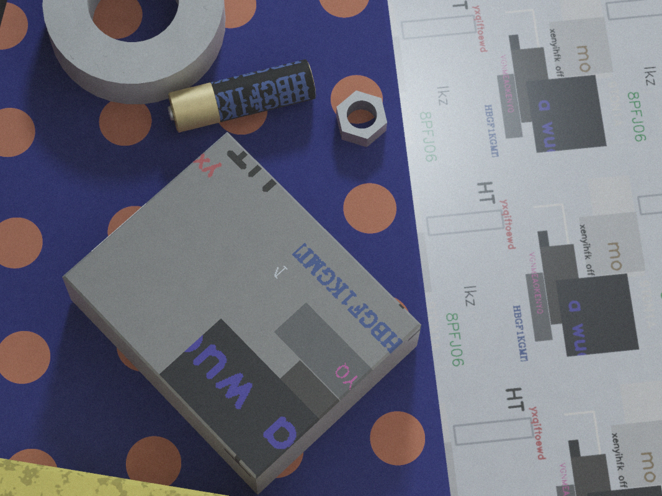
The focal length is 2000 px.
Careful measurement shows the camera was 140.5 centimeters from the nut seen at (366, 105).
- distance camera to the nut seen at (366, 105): 140.5 centimeters.
